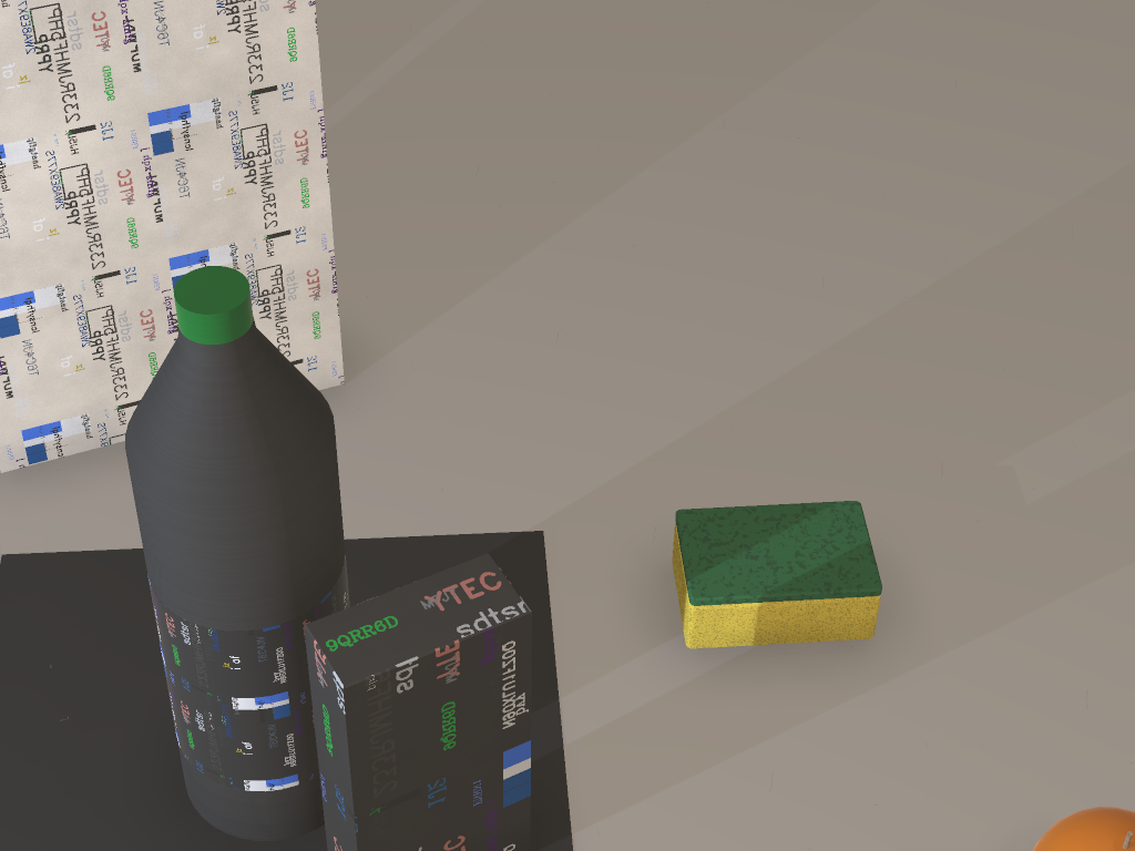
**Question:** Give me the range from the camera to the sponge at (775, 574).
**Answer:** I'd estimate 1102 millimeters.

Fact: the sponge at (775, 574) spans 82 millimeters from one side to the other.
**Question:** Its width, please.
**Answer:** 82 millimeters wide.

